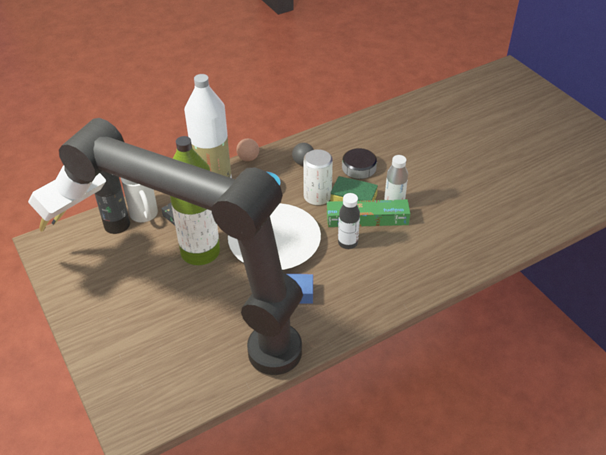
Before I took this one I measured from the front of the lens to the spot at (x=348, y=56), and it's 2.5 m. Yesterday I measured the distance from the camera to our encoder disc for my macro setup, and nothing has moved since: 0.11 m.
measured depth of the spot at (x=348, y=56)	2.5 m.
